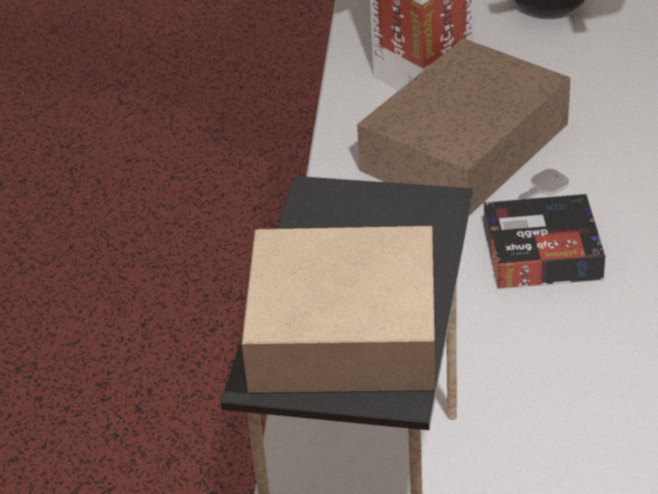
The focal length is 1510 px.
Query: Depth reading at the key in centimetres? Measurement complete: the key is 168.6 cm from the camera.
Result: 168.6 cm.
